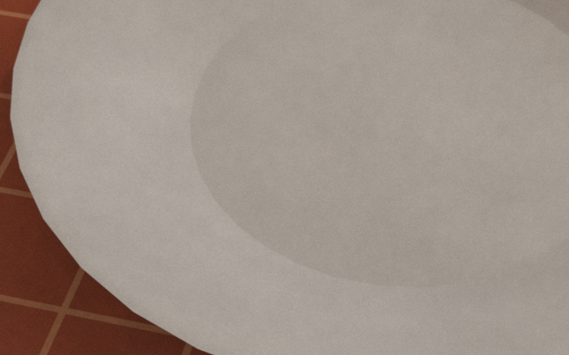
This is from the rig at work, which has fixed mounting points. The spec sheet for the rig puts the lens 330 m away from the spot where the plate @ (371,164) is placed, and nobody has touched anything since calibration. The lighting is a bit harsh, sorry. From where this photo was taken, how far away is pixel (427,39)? Roughly 357 mm from the viewpoint.
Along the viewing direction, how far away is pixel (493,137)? Pixel (493,137) sits about 331 mm away.
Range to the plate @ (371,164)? It looks closer to 326 mm, so I'd double-check that 330 m.
